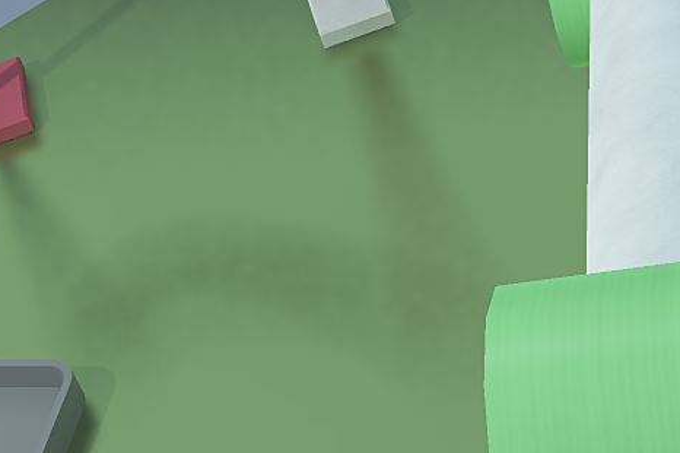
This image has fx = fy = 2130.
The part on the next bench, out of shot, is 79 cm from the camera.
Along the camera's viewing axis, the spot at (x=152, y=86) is 146 cm out.
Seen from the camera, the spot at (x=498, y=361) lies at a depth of 55 cm.
